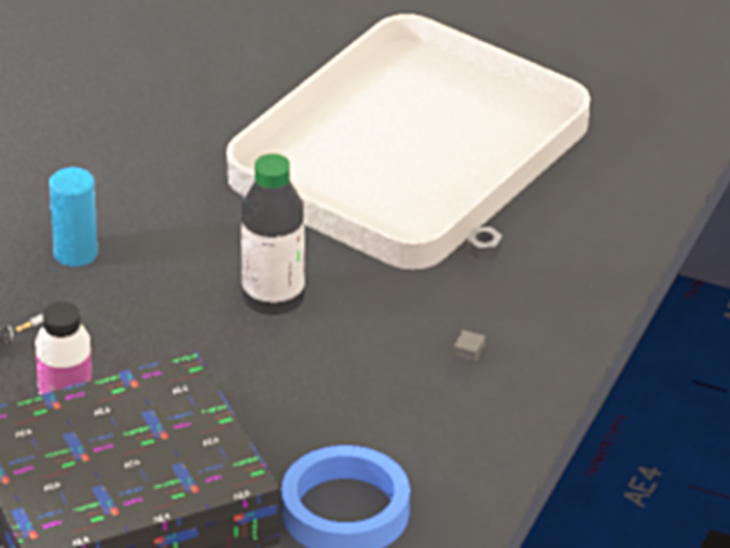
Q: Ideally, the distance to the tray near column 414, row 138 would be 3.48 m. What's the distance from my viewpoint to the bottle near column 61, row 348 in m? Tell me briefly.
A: The depth is 2.71 m.
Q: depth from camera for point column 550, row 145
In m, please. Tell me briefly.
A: It's about 3 m away.
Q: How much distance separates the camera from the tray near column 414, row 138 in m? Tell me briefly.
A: 3.03 m.
